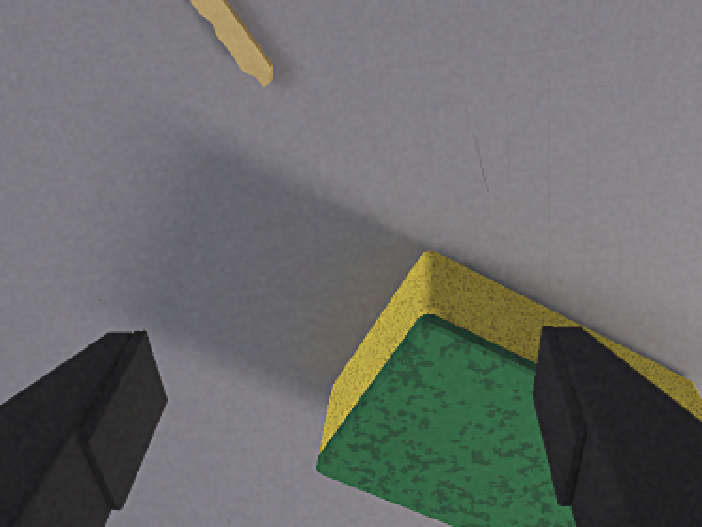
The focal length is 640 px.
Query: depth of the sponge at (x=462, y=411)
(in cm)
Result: 17.7 cm.
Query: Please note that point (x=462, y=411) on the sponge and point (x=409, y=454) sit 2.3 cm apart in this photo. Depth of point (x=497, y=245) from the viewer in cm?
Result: Depth: 18.4 cm.
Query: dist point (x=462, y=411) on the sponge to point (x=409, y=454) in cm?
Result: You said it's 2.3 cm.
